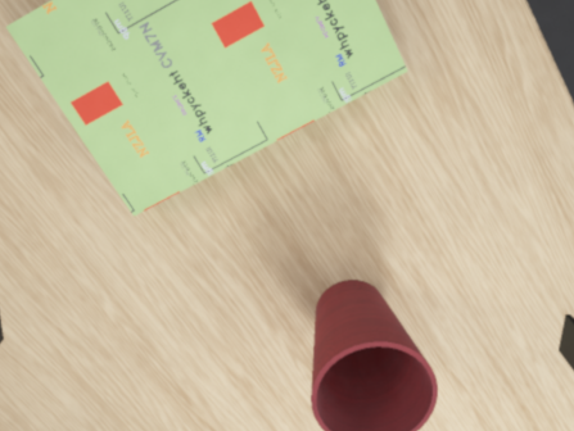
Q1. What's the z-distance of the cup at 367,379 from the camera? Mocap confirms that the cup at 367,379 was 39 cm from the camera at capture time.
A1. 39 cm

